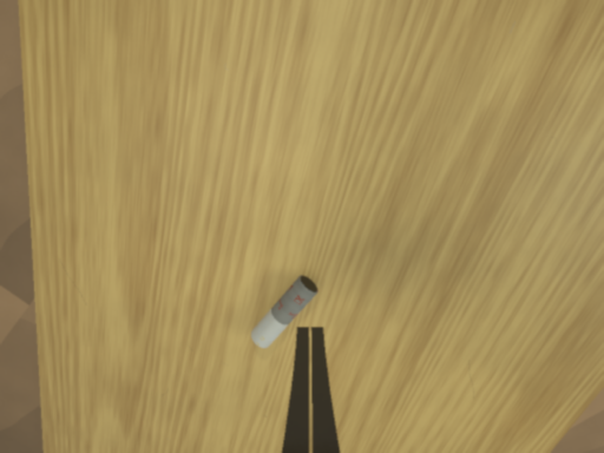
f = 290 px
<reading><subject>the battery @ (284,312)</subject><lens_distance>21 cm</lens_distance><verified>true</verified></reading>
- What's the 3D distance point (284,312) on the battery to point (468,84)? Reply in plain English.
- It comes to 18.6 cm.
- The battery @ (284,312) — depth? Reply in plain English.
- That's 21 cm.
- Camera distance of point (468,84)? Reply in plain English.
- It's 17.3 cm away.
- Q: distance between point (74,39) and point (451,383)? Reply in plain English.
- Straight line: 36.4 cm.
